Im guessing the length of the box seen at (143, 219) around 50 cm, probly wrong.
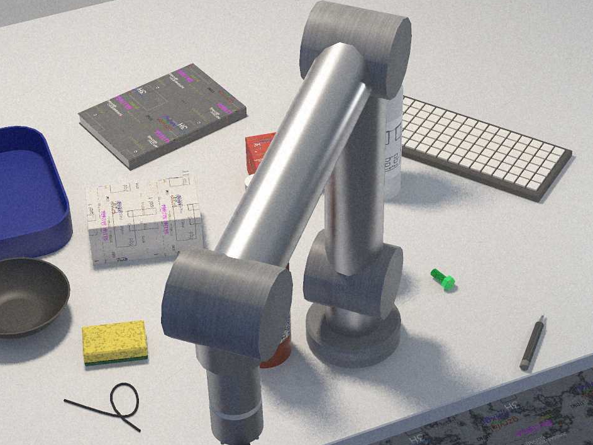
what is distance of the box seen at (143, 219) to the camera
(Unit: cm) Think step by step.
Real span: about 16.1 cm
Edge pixels: (88, 226), (200, 213)
Span in pixels = sqrt((200 - 88)^2 + (226 - 213)^2) = 113 px
Focal length: about 1660 px
Depth = focal length * real span / span in pixels = 1660 * 16.1 / 113 = 236.5 cm
